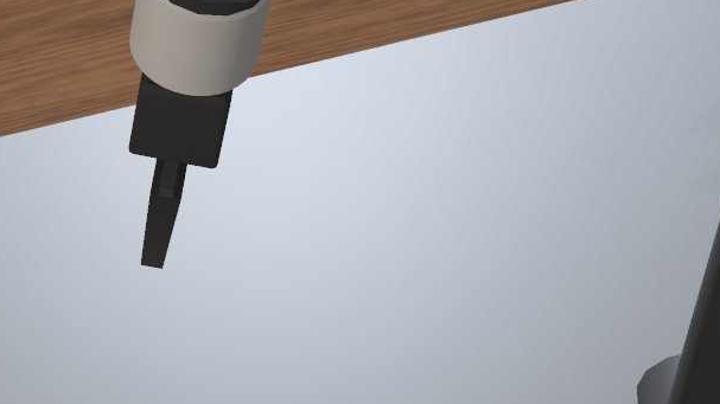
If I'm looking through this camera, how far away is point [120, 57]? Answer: roughly 10.9 feet
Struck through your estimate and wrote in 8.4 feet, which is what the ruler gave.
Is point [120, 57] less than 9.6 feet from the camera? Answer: yep
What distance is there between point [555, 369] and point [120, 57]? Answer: roughly 3.1 feet
